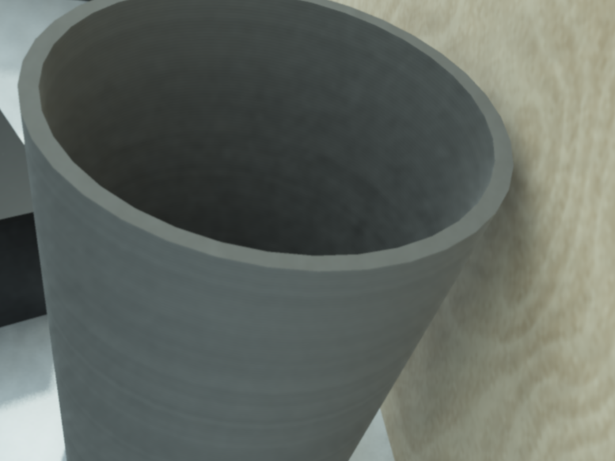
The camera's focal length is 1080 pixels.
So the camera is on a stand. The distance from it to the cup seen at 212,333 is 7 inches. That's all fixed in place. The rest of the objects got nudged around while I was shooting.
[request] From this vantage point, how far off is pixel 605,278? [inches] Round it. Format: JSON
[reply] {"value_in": 7}
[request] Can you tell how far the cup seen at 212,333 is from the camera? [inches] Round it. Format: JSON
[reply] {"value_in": 7}
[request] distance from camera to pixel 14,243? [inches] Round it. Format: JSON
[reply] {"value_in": 10}
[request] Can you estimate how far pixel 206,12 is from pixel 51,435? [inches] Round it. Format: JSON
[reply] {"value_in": 4}
